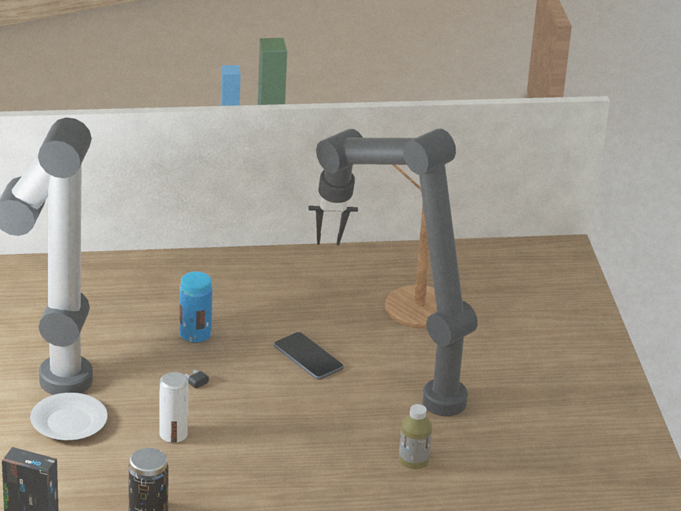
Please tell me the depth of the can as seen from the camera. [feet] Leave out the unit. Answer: 13.4
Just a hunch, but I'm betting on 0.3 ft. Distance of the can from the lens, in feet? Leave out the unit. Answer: 13.4
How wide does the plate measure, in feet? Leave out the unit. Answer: 0.5
